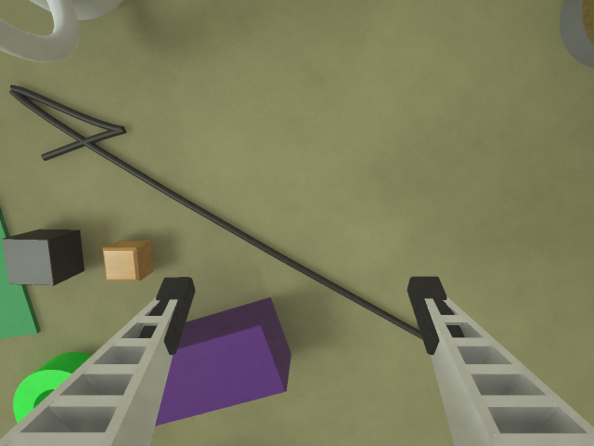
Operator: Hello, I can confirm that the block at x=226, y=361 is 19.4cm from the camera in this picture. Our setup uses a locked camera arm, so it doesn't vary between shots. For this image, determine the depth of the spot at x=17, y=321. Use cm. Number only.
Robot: 23.8
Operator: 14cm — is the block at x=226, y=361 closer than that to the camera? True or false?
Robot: False.
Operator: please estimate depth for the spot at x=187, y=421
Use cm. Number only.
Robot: 24.8
